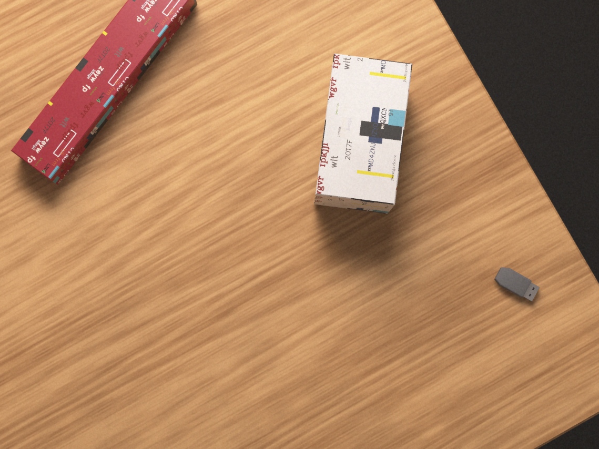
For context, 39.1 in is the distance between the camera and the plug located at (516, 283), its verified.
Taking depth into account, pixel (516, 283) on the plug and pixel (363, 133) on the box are 7.5 in apart.
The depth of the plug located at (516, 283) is 39.1 in.
